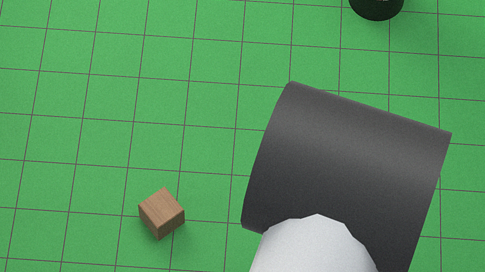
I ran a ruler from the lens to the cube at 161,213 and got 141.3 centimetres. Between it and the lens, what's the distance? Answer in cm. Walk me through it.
Depth = 141.3 cm (from the question)
Answer: 141.3 cm
